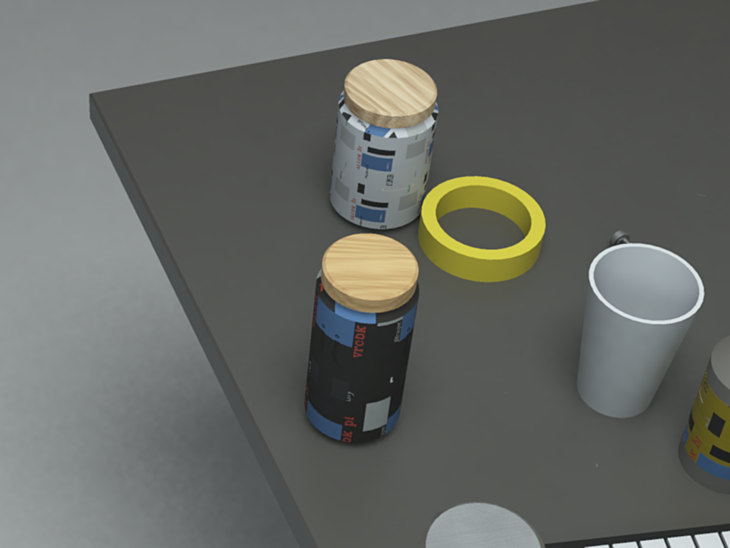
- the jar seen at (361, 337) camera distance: 99 centimeters
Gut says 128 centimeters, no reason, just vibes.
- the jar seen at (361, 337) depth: 99 centimeters
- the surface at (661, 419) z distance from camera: 111 centimeters
